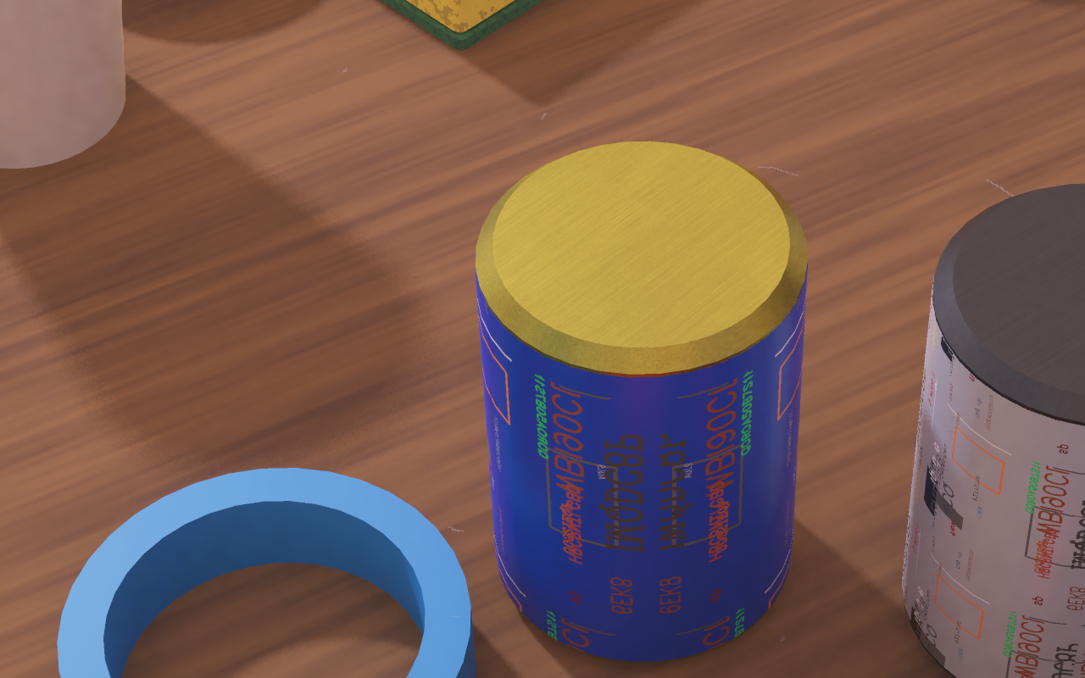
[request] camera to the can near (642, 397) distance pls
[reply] 56.6 cm
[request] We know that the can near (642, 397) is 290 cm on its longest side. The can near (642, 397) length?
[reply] 290 cm can't be right. It looks like about 12.6 cm.
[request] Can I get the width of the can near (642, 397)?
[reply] 7.2 cm
